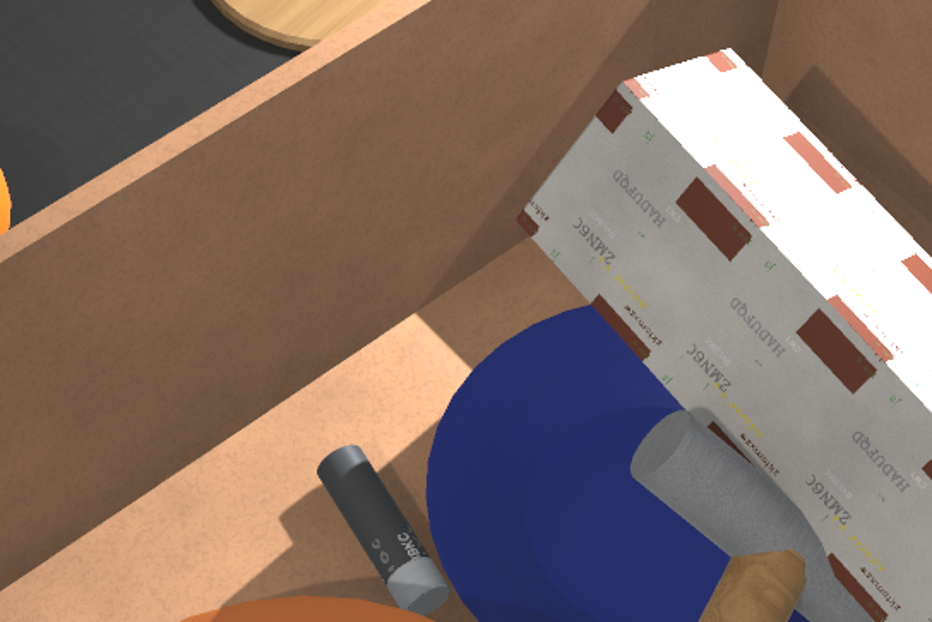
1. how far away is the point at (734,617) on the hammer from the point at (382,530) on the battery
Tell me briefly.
They're about 134 mm apart.
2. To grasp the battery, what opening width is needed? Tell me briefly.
That'd be about 17 mm.
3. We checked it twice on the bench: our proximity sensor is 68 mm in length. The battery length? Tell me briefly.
About 67 mm.
